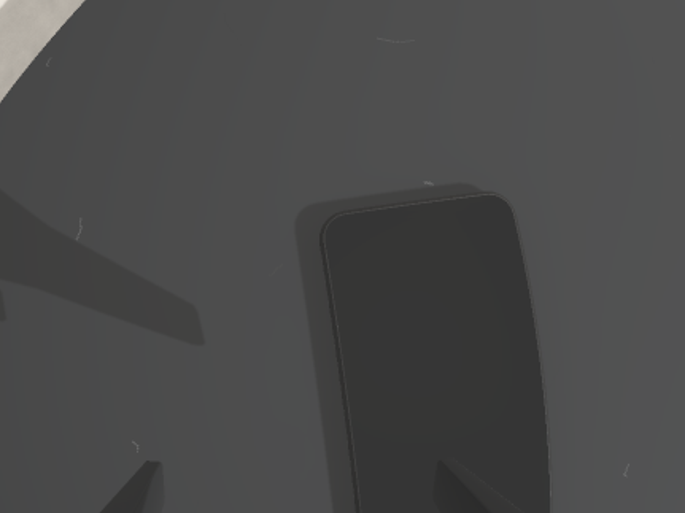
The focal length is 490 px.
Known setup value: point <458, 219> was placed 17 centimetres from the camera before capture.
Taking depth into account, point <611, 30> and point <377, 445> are 21.3 centimetres apart.
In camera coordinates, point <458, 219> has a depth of 17 centimetres.
